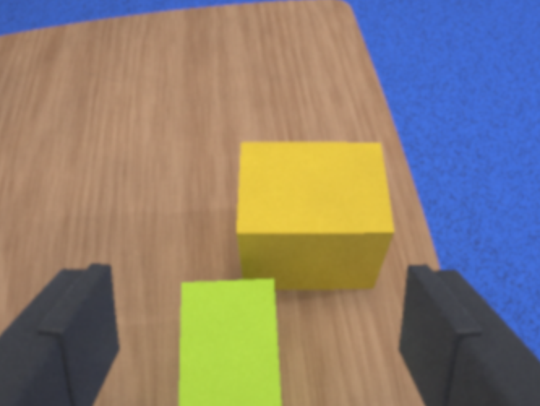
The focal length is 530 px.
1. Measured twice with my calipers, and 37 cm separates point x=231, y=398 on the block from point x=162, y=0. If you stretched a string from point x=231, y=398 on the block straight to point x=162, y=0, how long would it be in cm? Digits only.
37
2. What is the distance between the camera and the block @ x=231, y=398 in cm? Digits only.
21.8
